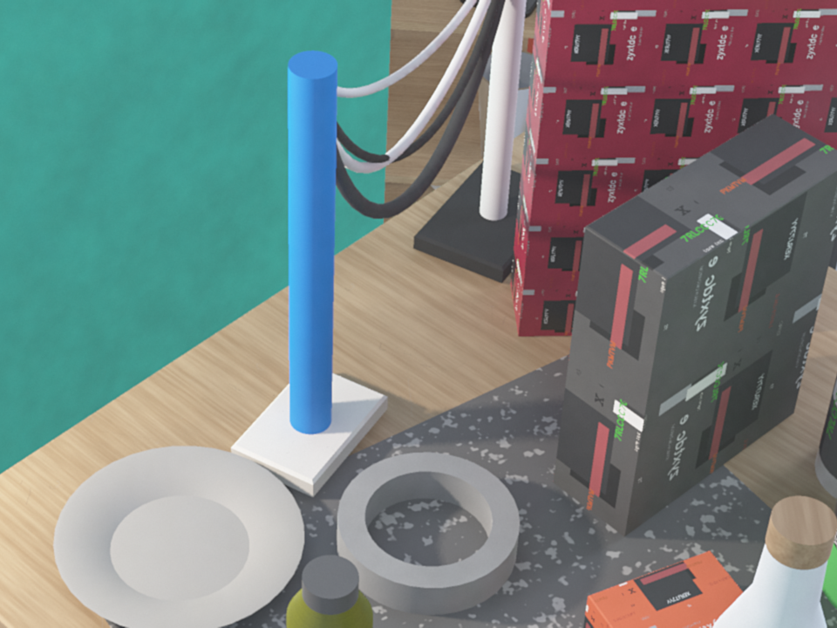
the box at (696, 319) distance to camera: 110.8 cm
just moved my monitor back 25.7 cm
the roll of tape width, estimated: 10.7 cm
